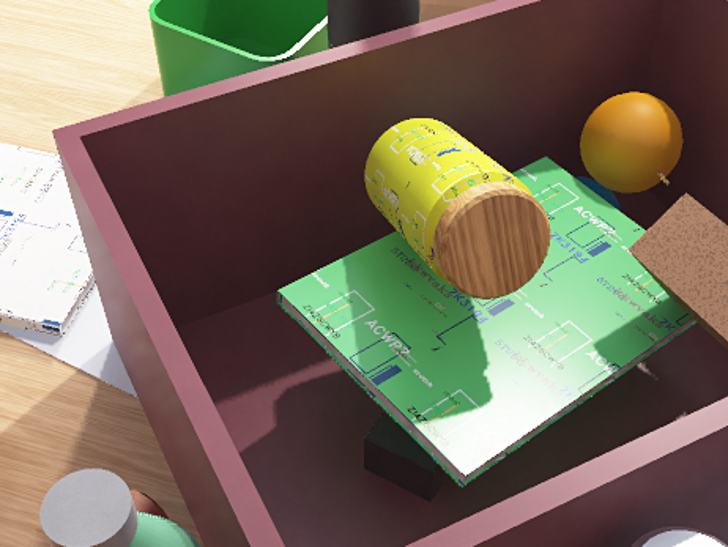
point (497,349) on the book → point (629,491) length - 151 mm
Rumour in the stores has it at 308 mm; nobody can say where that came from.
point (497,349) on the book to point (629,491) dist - 151 mm
